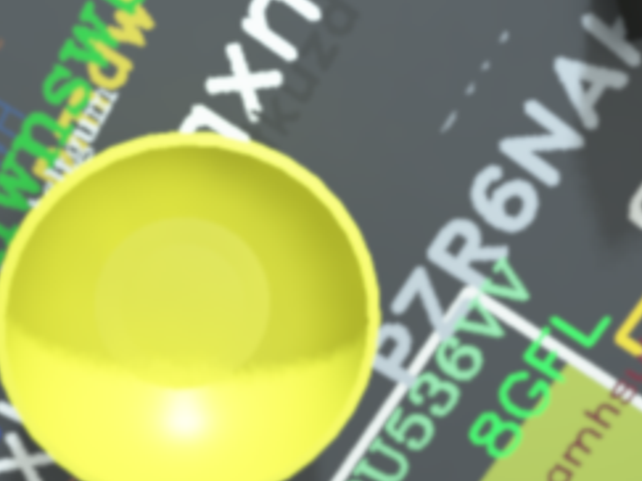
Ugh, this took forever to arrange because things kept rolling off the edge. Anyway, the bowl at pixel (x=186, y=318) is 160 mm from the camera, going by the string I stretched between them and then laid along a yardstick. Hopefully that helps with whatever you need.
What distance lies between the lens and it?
160 mm

